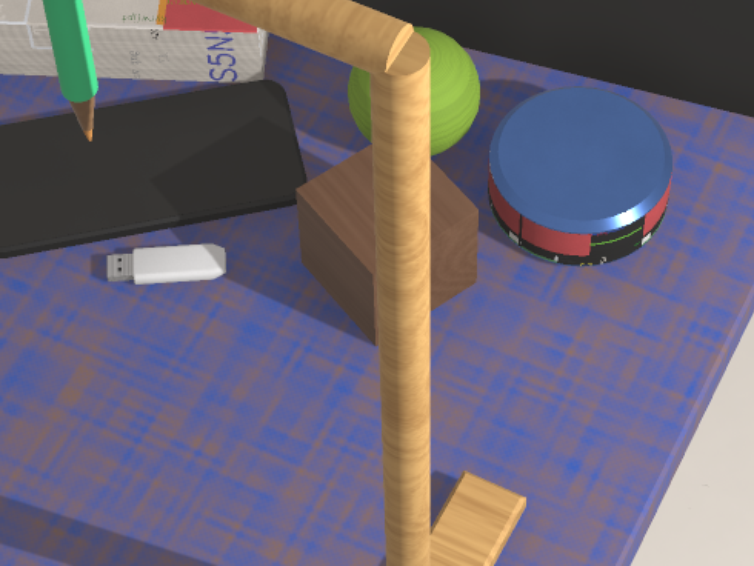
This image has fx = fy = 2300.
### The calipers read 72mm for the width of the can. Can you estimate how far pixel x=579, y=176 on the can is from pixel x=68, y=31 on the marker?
341mm.

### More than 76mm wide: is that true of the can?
No.

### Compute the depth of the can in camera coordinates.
902mm.

